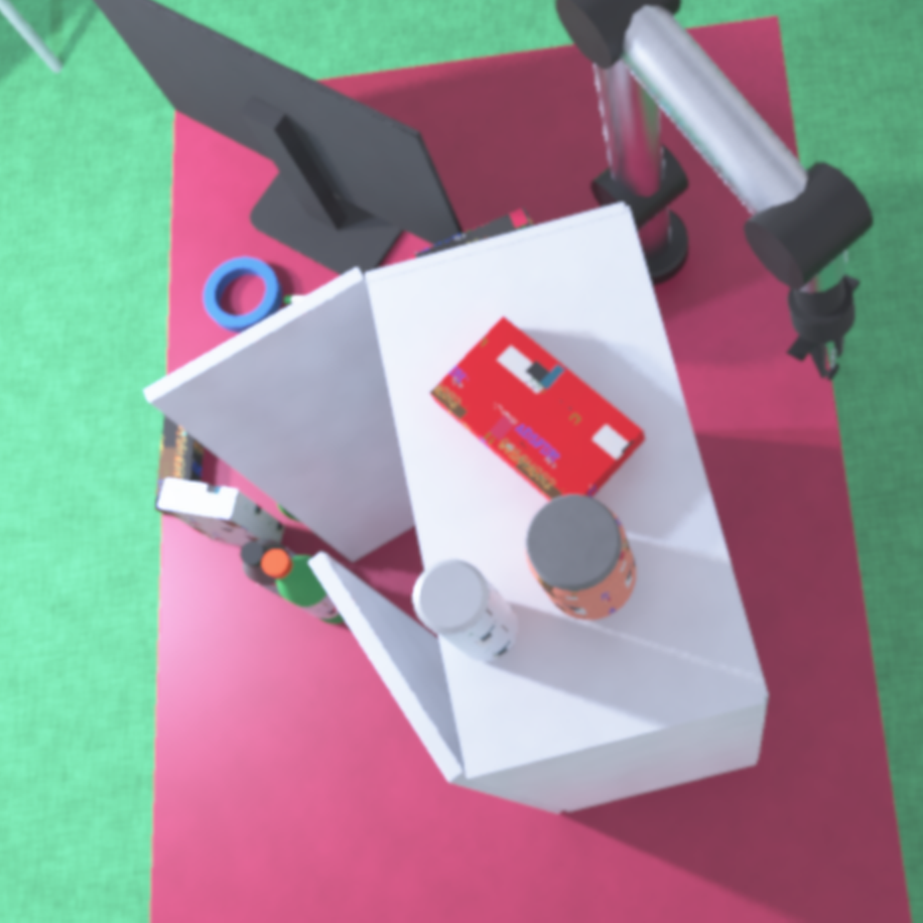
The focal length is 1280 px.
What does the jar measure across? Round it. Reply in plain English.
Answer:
Around 7 centimeters across.
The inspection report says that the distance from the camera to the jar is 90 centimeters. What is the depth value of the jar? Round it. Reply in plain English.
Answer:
Using the given value, 90 centimeters.
